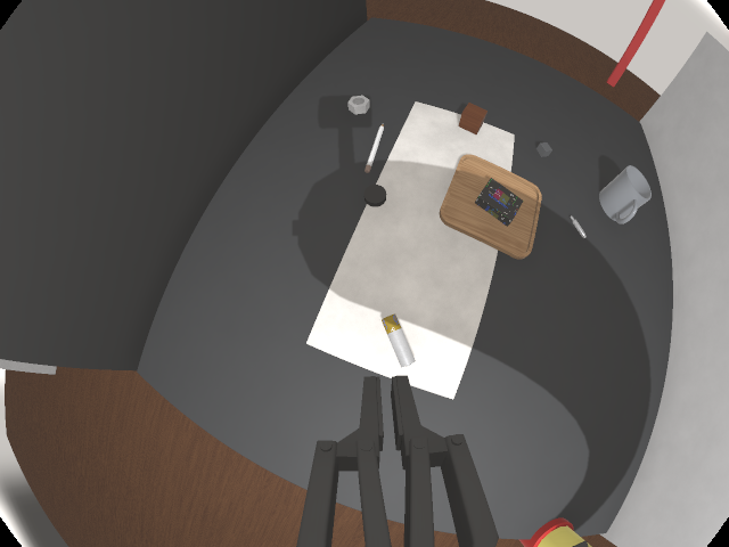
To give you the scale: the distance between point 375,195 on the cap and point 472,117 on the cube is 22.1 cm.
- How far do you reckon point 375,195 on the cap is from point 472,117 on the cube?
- Point 375,195 on the cap and point 472,117 on the cube are 22.1 cm apart.
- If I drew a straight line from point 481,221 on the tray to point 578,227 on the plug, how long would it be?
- Going straight from point 481,221 on the tray to point 578,227 on the plug covers 18.1 cm.
